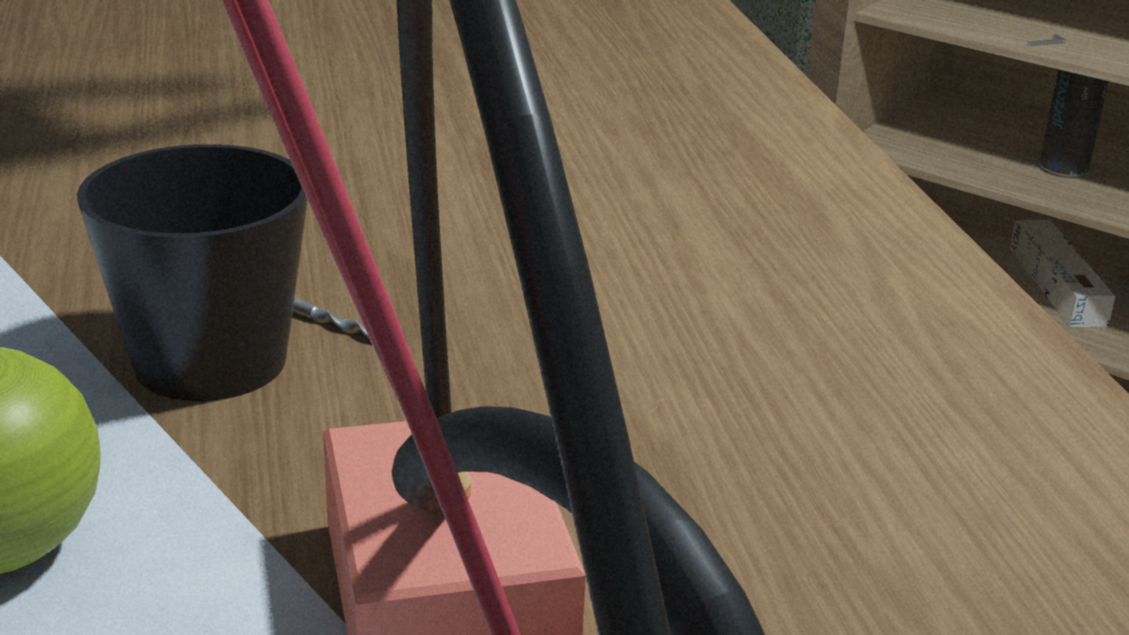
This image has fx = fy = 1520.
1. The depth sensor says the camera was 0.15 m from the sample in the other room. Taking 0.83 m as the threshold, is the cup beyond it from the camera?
no
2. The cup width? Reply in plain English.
The true width of the cup is 0.08 m.
